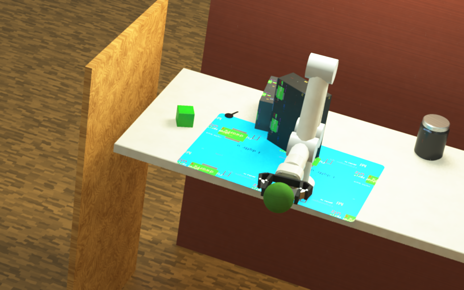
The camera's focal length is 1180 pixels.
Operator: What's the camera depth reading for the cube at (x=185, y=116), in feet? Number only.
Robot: 10.7
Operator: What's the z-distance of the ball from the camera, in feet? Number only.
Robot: 8.9
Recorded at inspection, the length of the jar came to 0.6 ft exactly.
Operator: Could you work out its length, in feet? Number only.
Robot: 0.6
